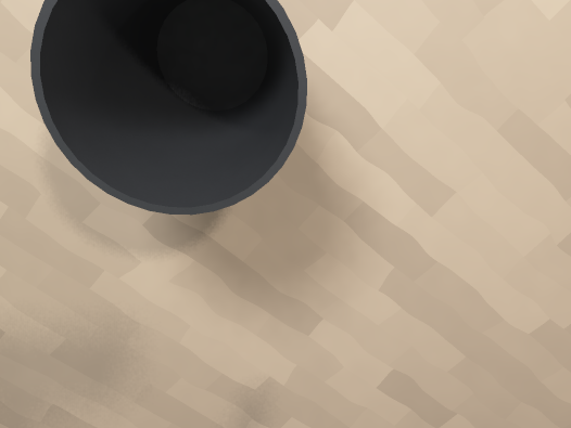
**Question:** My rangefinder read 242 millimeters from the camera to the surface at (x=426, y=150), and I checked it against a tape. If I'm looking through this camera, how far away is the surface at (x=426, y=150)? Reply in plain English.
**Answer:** 242 millimeters, as you mentioned.

